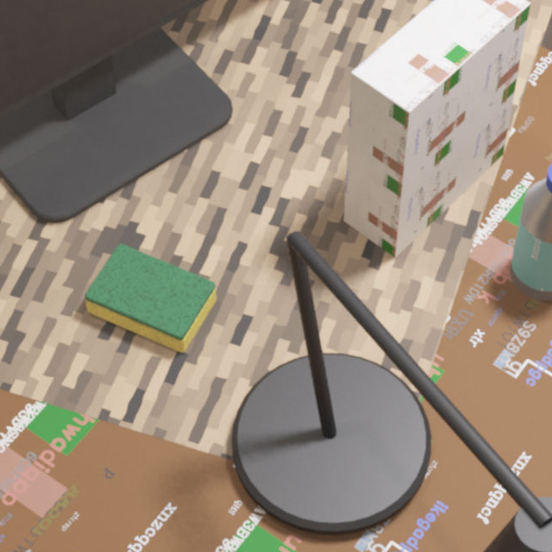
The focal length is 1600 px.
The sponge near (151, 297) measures 0.07m across.
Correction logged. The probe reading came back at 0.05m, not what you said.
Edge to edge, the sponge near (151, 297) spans 0.05m.
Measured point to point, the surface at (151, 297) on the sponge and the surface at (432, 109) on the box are 0.22m apart.
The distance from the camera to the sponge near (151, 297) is 1.02m.
